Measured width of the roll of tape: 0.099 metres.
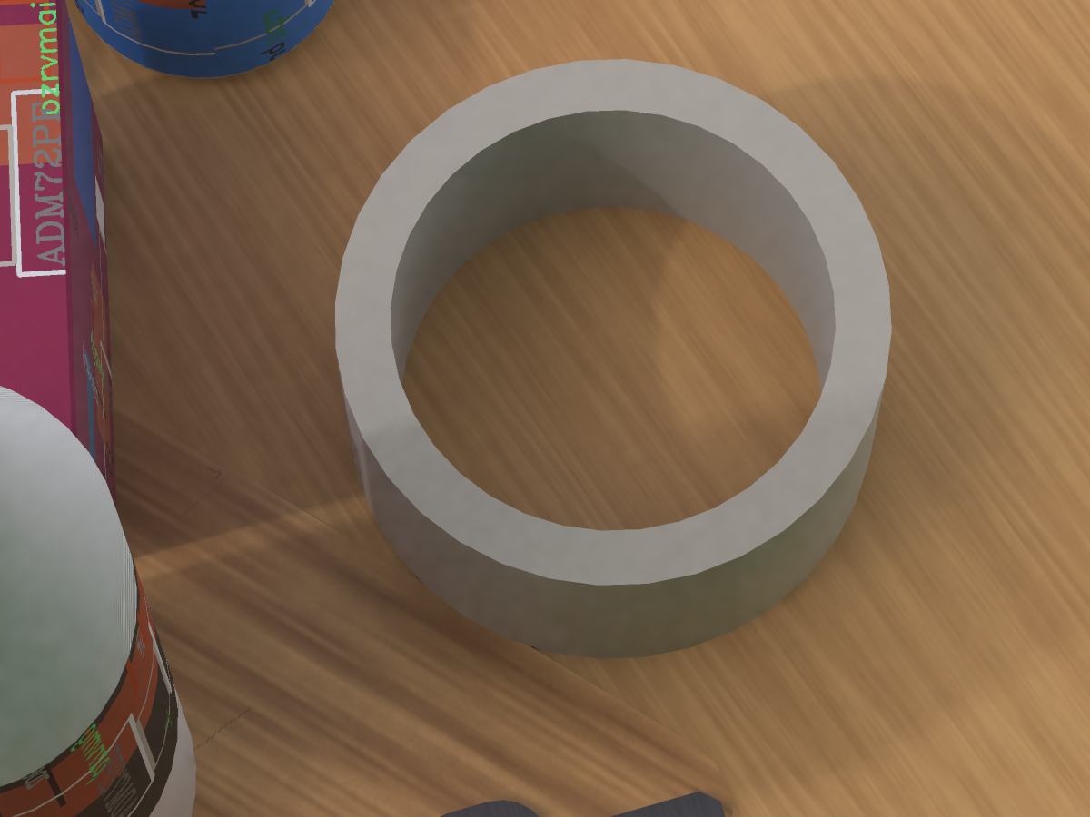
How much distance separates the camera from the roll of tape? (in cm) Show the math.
Physical size = 9.9 cm, as given
Opposite edges: (335, 321), (881, 395)
Size in pixels = √((881 − 335)² + (395 − 321)²) = 551 px
Focal length ≈ 4670 px
Depth = focal length × physical size ÷ size in pixels = 4670 × 9.9 ÷ 551 = 83.9 cm
